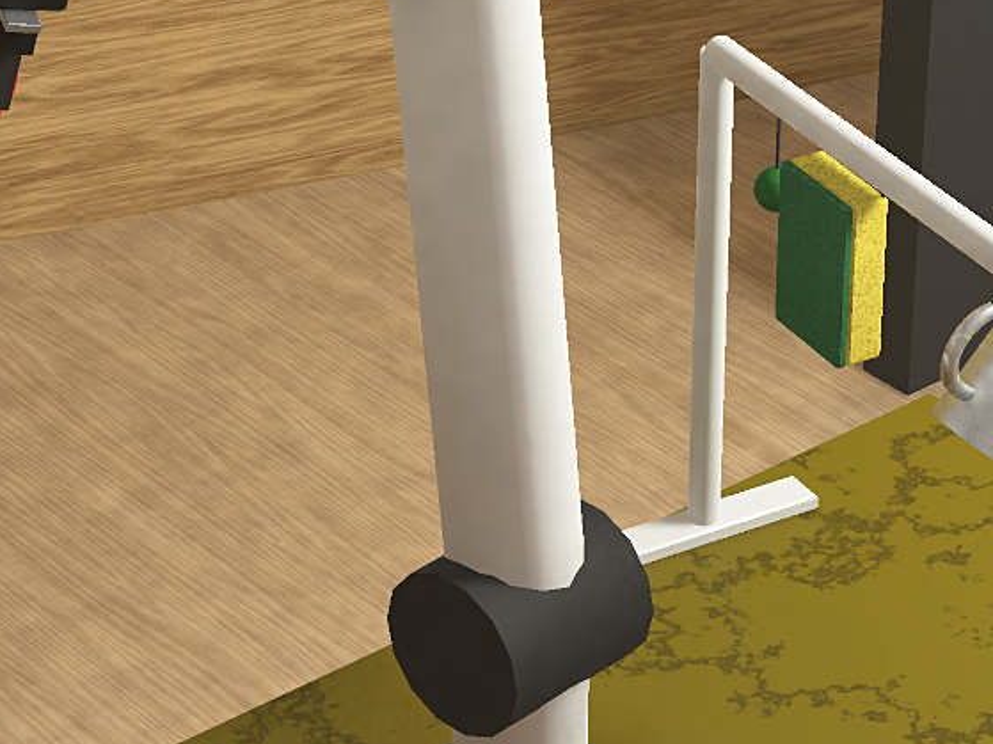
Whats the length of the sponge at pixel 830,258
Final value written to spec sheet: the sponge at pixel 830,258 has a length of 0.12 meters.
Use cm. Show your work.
Actual size ≈ 12.0 cm (given)
No estimate is needed, so the answer is 12.0 cm.
